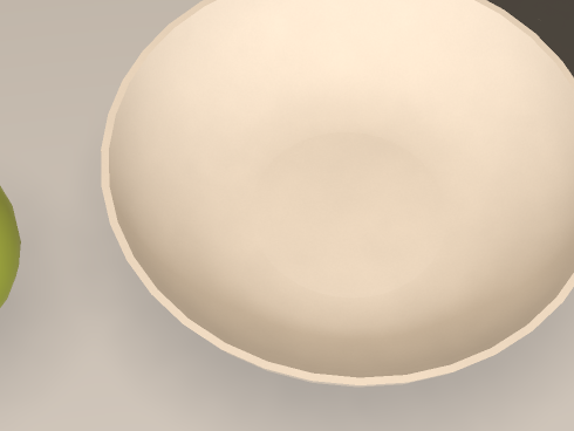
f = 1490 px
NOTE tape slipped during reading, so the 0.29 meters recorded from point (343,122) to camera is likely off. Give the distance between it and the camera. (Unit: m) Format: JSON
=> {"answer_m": 0.632}
